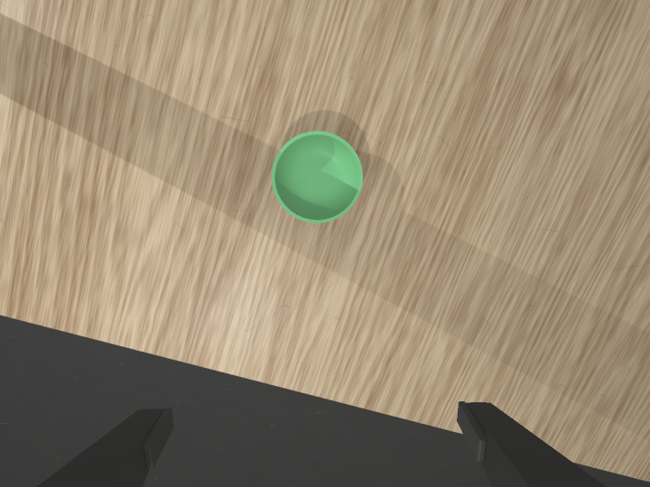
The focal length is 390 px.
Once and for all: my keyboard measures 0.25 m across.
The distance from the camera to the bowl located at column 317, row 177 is 0.37 m.
